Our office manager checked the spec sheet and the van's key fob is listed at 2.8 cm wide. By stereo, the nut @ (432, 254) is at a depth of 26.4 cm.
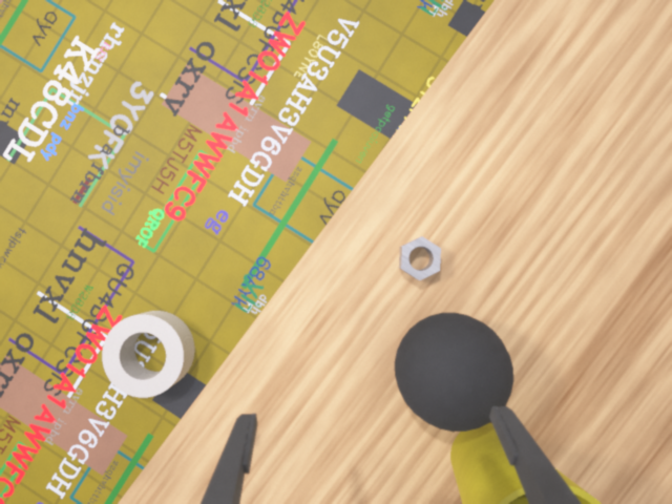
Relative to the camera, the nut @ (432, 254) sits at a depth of 26.4 cm.
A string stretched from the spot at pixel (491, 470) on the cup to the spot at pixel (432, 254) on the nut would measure 12.9 cm.
